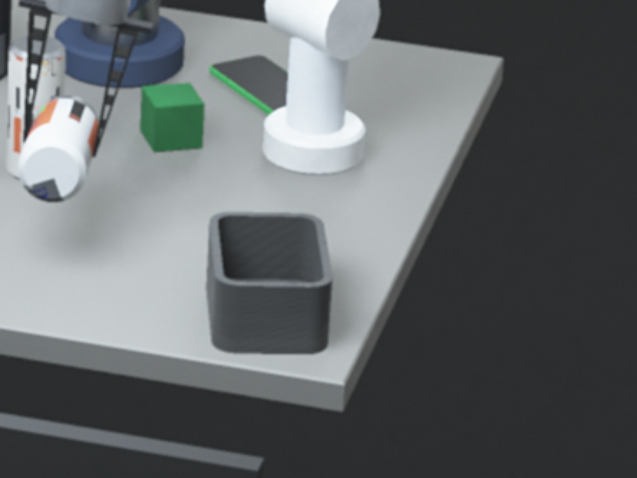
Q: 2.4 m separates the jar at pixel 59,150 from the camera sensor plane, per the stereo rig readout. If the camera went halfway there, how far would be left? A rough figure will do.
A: 1.2 m
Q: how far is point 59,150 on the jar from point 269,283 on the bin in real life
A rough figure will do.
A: 0.2 m
